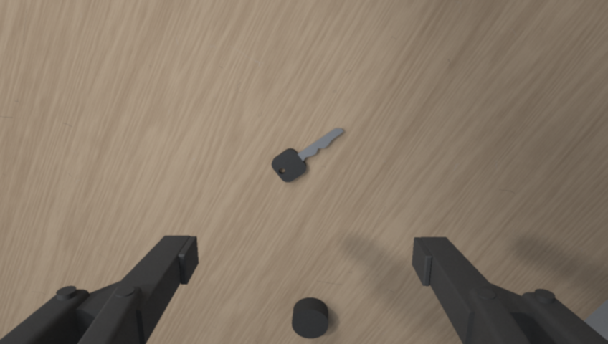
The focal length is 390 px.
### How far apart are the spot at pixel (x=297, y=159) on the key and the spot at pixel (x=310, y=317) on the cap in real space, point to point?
11.3cm

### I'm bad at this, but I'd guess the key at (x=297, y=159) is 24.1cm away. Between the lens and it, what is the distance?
24cm

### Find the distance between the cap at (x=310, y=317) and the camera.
27.1cm

